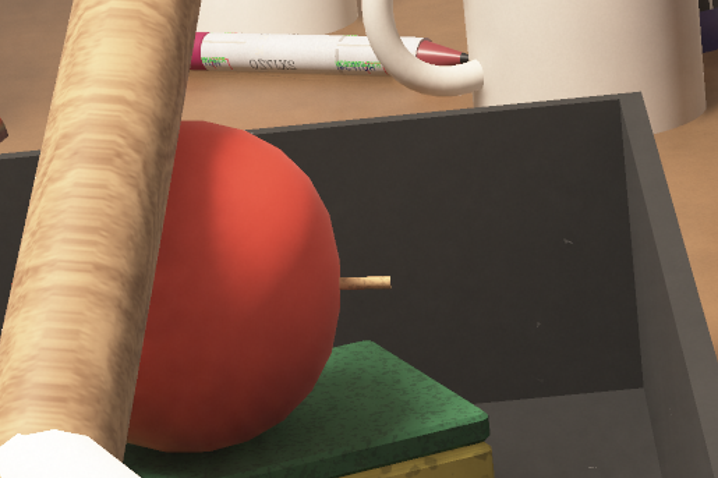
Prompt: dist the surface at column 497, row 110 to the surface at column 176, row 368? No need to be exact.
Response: approximately 16cm

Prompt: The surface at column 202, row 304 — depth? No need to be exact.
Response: approximately 59cm

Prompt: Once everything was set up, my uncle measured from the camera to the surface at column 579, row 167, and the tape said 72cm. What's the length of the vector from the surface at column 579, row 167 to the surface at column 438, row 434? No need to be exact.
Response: approximately 13cm

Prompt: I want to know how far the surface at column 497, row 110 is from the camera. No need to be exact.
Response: approximately 72cm

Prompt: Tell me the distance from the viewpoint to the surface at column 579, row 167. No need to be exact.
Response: 72cm

